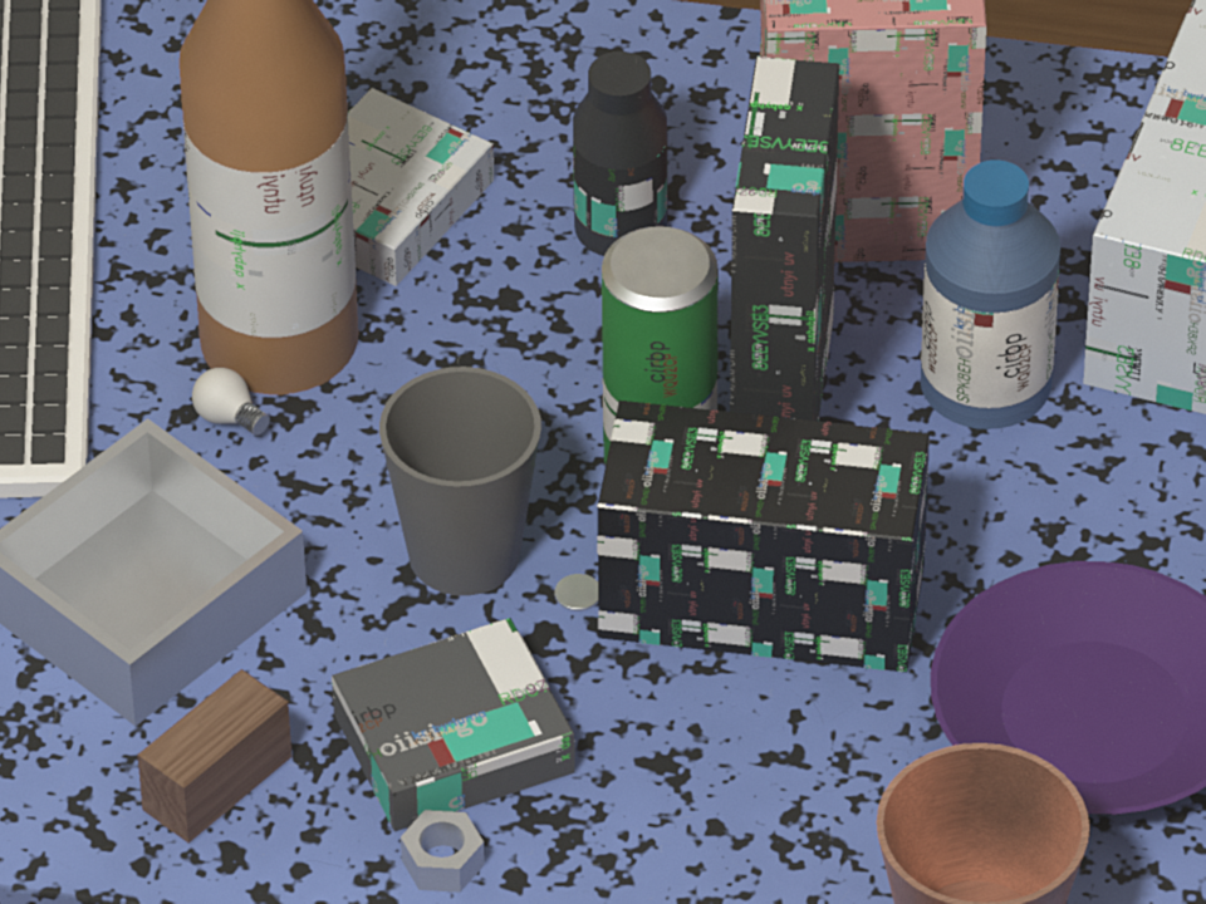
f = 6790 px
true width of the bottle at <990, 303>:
0.06m
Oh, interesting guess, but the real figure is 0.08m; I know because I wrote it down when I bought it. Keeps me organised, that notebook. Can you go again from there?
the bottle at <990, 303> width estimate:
0.08m
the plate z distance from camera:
4.01m
